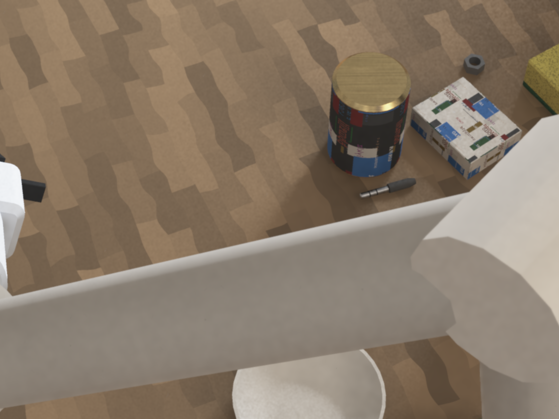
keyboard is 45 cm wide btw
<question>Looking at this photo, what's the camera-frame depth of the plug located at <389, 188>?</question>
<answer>Roughly 128 cm from the viewpoint.</answer>
